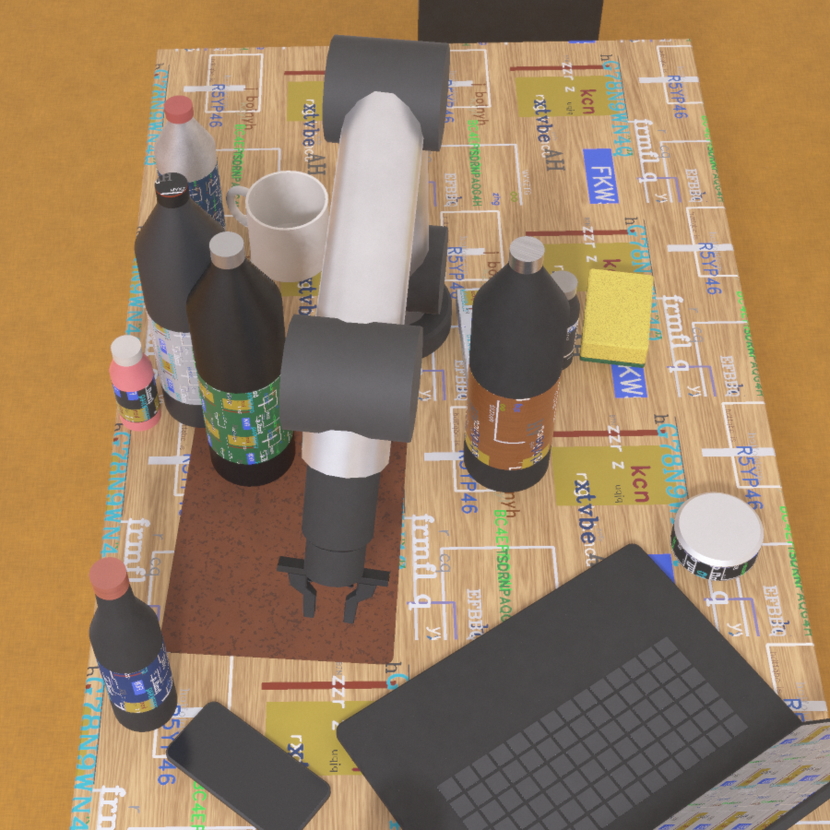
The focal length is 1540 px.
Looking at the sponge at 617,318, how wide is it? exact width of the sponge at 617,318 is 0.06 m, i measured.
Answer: 0.06 m
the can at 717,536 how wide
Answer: 0.07 m
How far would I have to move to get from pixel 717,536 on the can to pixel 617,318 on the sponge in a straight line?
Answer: 0.24 m
